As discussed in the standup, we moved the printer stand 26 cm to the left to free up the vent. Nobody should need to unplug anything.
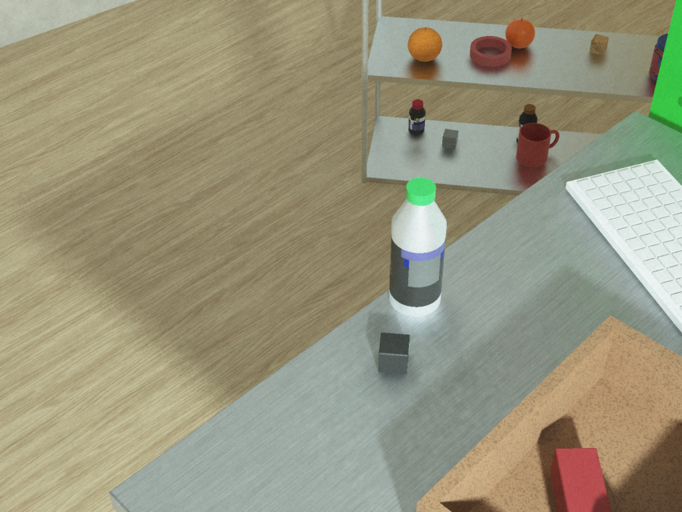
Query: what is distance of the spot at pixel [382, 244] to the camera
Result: ~255.9 cm.
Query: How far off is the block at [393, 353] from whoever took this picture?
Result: ~106.9 cm.
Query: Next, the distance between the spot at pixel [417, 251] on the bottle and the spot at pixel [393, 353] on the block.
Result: ~10.8 cm.
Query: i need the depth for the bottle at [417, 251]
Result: ~108 cm.
